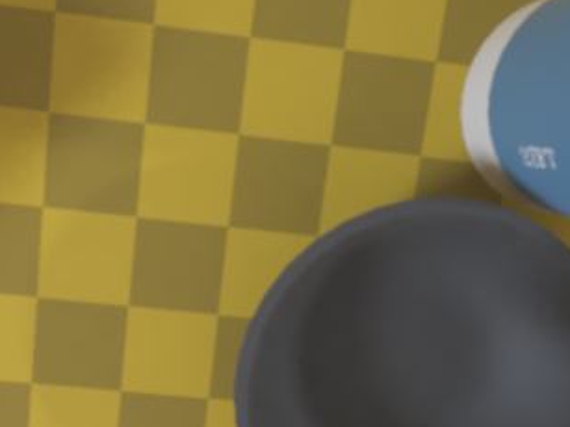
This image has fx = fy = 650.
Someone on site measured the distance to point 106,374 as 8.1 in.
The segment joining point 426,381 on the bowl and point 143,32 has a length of 5.6 in.
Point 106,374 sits 8.1 in from the camera.
